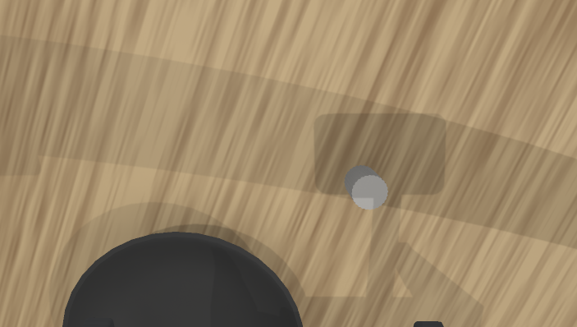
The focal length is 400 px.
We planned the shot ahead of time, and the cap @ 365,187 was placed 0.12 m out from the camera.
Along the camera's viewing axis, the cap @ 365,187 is 0.12 m out.
